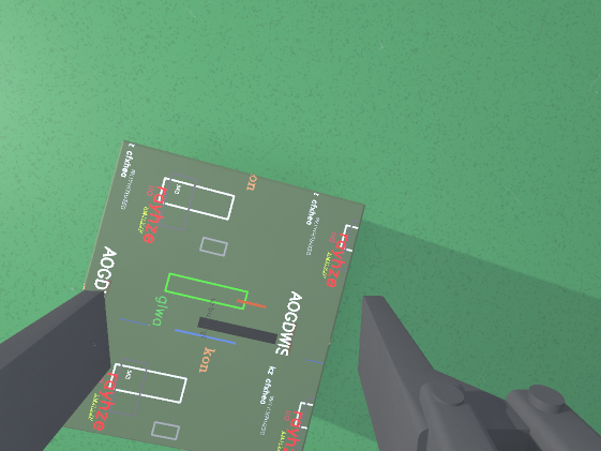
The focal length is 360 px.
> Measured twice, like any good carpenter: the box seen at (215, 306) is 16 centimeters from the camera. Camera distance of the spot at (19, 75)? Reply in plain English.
The distance from the camera to the spot at (19, 75) is 24.2 centimeters.
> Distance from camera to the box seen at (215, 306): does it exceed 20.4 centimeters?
no
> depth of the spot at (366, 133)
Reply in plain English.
The spot at (366, 133) has a depth from the camera of 26.6 centimeters.
